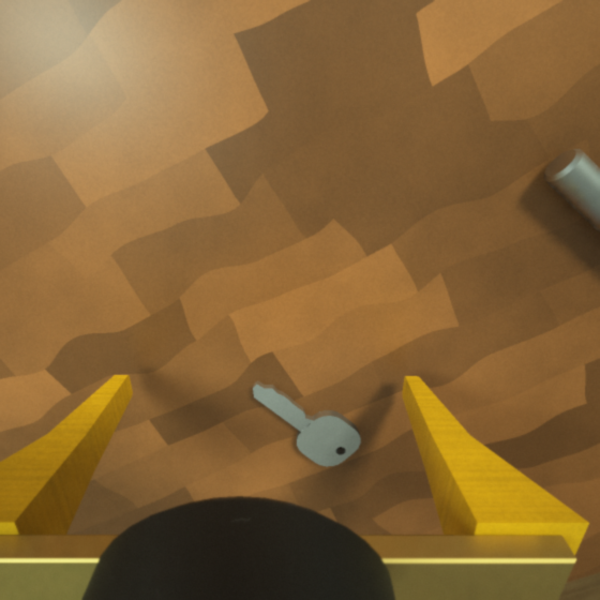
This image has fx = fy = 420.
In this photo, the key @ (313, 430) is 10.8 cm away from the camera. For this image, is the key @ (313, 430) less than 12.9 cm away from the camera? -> yes
